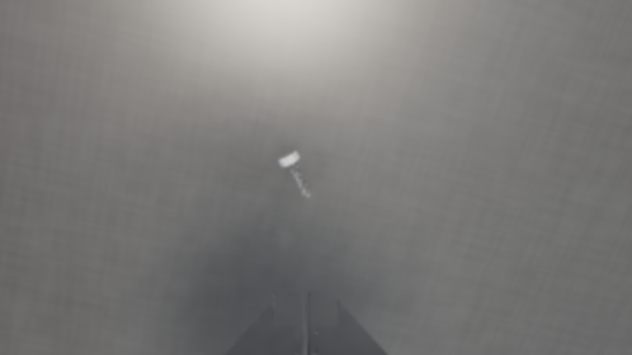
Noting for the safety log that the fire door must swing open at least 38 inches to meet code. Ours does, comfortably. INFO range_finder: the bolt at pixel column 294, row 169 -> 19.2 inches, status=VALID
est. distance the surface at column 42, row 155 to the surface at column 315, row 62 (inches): 10.4
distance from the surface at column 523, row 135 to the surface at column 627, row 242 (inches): 6.7
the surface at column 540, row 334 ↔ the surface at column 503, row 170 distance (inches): 7.8
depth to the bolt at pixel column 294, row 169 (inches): 19.2
